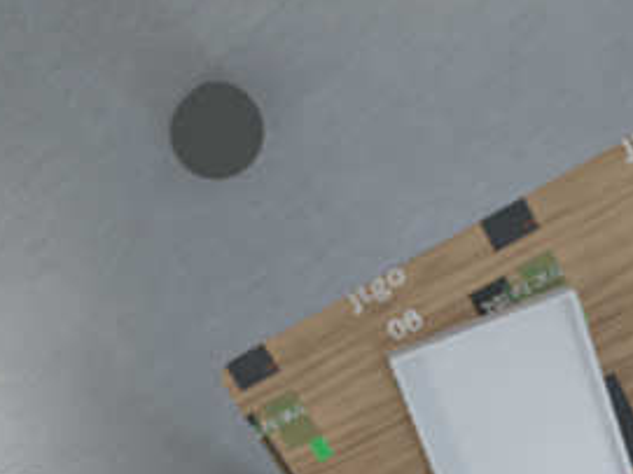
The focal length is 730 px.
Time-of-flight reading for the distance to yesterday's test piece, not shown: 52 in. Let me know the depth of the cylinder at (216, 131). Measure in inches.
Roughly 13.8 in
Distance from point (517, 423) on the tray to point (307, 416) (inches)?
Roughly 5 in
